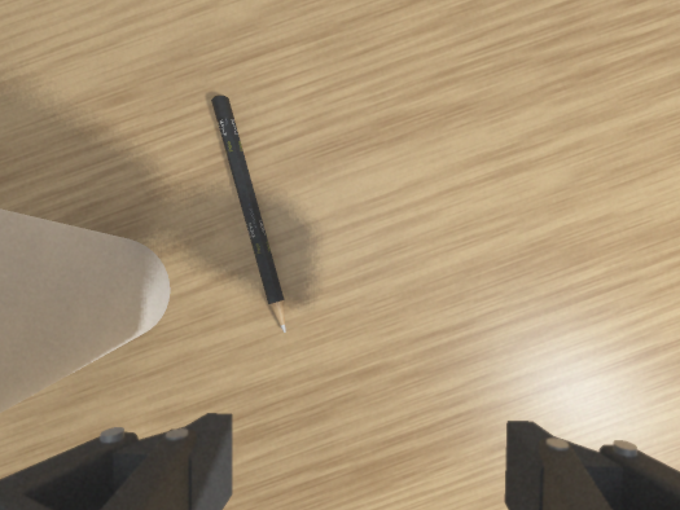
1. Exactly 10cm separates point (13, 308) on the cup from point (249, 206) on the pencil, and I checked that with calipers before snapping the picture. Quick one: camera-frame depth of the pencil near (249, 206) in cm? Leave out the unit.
18.8
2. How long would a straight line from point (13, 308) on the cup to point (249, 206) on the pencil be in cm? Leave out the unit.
10
